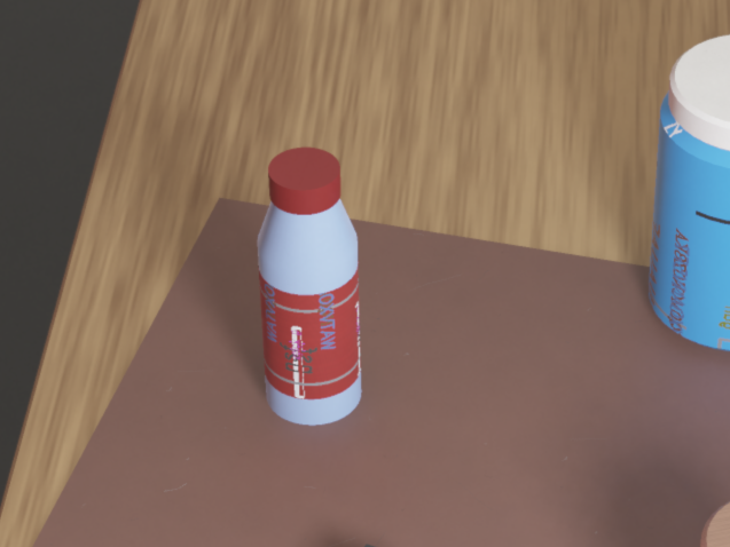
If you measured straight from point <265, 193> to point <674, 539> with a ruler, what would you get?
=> 303 millimetres
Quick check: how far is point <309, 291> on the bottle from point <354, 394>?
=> 71 millimetres
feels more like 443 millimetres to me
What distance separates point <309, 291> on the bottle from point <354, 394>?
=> 71 millimetres
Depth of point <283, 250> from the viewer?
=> 1081 millimetres
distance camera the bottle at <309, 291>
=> 1088 millimetres
